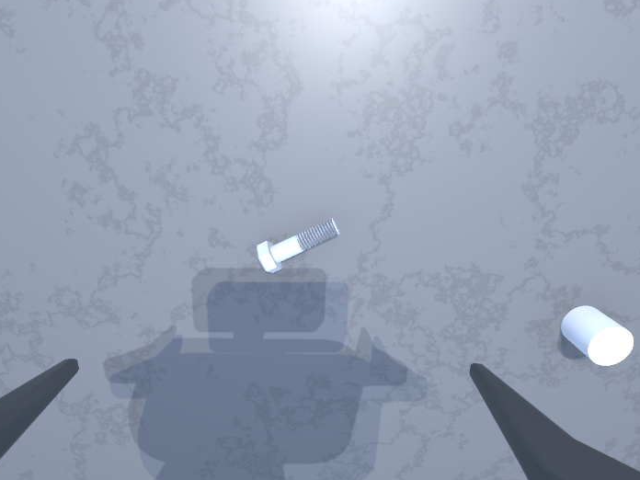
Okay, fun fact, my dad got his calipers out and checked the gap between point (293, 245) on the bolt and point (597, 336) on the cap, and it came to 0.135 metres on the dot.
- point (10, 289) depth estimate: 0.175 metres
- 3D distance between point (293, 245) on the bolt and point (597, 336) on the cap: 0.135 metres
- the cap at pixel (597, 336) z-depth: 0.164 metres
